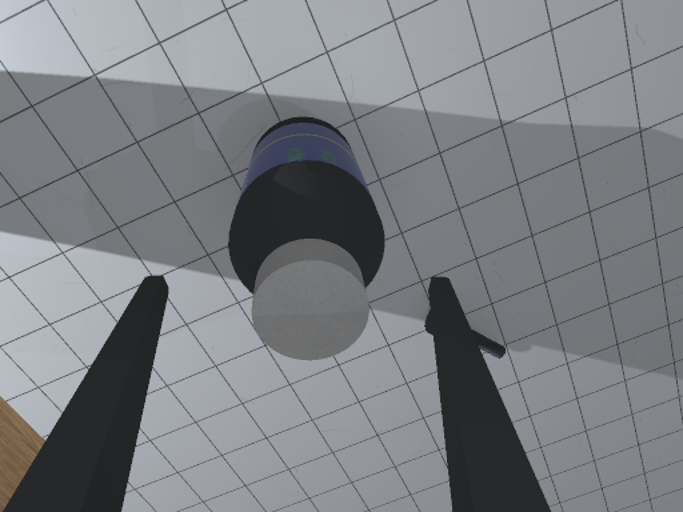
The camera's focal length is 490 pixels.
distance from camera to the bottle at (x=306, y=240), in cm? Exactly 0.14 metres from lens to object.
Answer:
14
